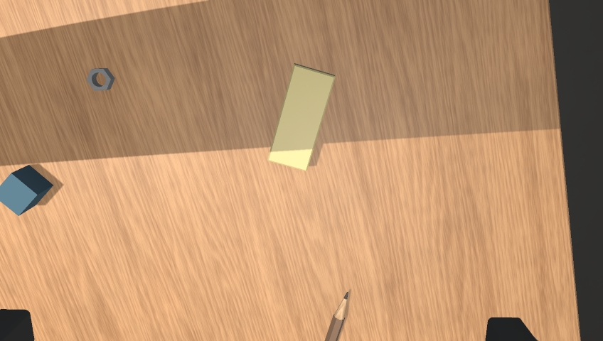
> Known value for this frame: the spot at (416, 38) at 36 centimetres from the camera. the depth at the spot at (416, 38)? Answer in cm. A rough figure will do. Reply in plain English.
36 centimetres from the camera.
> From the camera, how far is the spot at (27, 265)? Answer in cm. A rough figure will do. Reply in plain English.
It's 41 centimetres away.
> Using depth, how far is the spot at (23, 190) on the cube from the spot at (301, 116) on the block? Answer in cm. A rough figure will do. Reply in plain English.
It comes to 22 centimetres.
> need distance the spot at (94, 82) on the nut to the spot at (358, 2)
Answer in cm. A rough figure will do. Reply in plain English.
21 centimetres
